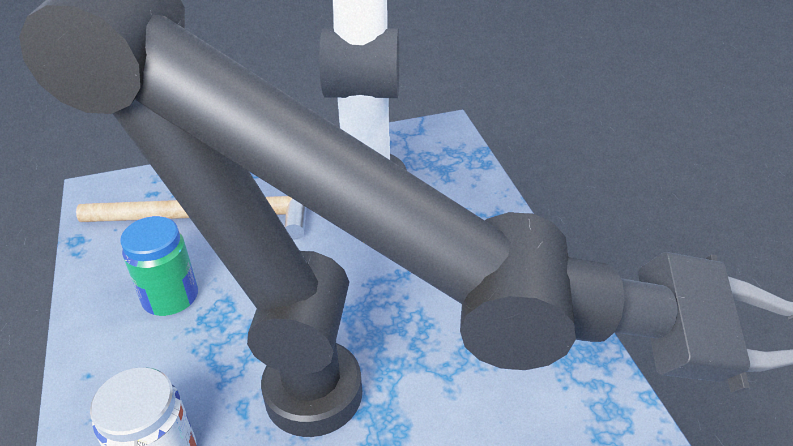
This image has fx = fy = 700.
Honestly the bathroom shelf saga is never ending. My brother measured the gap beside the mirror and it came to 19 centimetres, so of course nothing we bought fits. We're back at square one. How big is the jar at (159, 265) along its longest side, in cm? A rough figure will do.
12

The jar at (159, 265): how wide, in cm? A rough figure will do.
6

